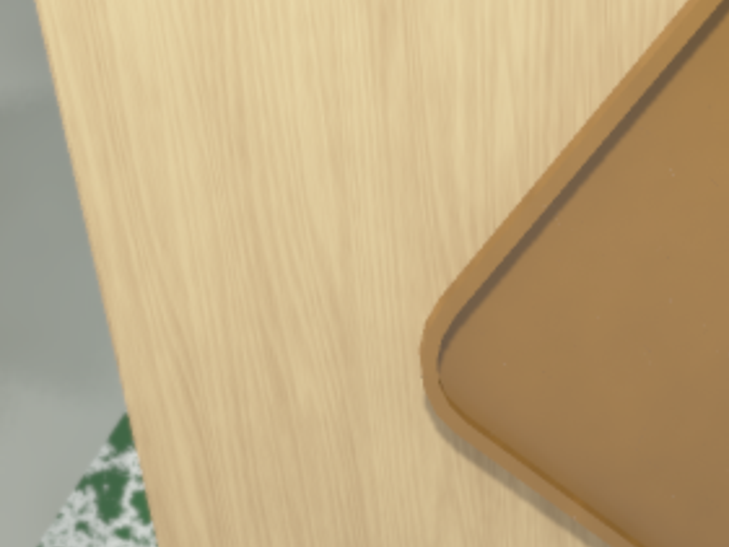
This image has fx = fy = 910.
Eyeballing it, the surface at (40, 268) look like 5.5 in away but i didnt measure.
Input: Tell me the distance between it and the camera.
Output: 38.4 in.
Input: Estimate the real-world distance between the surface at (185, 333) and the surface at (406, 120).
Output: 4.6 in.
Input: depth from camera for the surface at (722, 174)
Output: 13.3 in.
